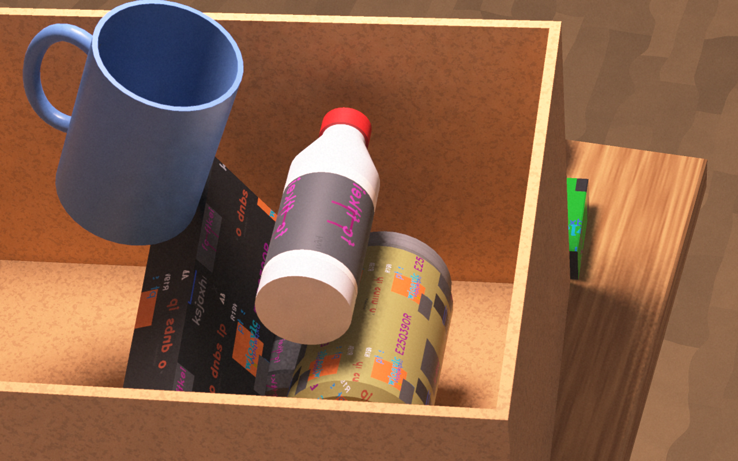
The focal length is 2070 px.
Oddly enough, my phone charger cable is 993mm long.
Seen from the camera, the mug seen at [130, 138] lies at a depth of 1121mm.
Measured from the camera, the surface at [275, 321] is 1140mm away.
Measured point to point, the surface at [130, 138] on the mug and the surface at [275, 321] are 128mm apart.
